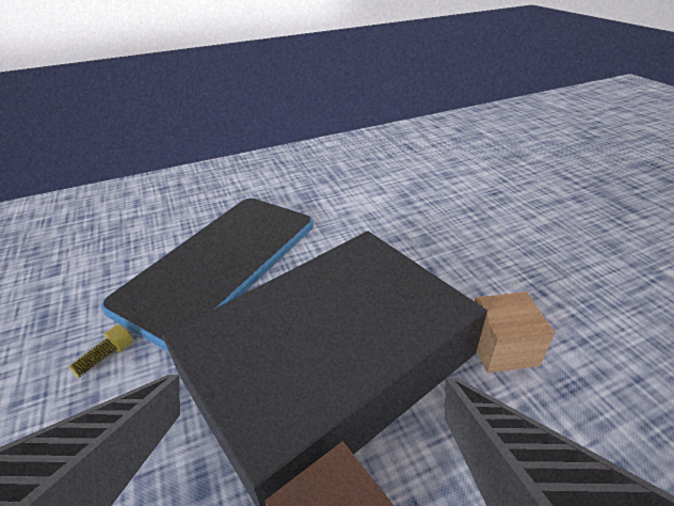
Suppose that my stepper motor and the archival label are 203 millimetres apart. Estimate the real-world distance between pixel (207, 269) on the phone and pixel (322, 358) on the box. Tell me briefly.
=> Somewhere around 139 millimetres.
